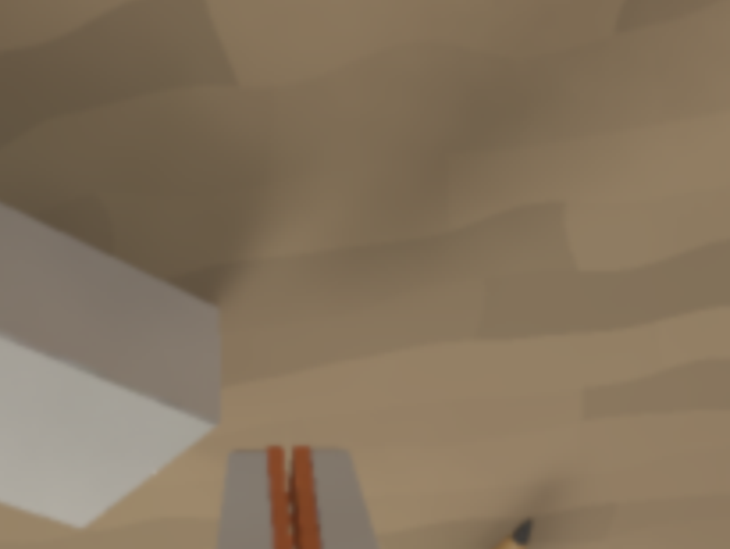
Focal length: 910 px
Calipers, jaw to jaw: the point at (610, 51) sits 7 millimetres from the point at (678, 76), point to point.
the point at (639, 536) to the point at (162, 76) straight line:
106 millimetres.
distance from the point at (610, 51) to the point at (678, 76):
7 millimetres.
